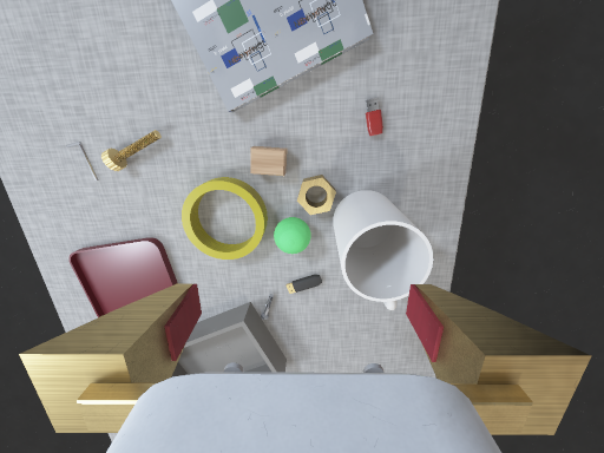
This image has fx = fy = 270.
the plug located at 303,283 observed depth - 35 cm
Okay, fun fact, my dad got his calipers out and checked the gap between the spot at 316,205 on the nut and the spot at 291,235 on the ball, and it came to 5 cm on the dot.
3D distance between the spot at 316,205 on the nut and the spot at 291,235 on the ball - 5 cm
